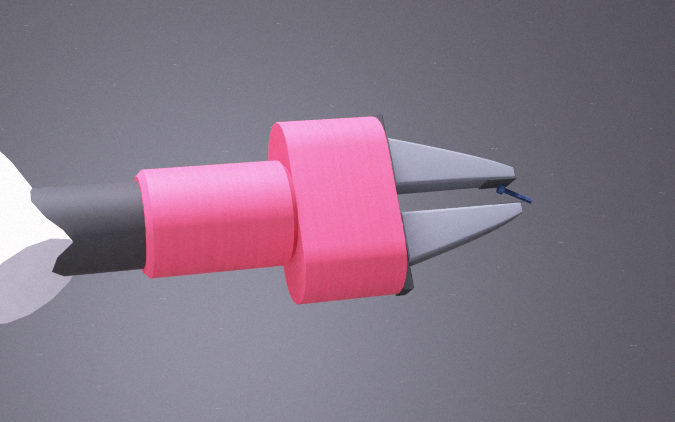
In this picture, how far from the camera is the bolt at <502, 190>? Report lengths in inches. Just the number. 24.4
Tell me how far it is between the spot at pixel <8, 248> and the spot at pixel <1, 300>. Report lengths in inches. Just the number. 1.3
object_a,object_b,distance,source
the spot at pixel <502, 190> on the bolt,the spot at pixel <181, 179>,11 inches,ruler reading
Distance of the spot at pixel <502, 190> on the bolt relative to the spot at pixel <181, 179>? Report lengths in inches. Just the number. 11
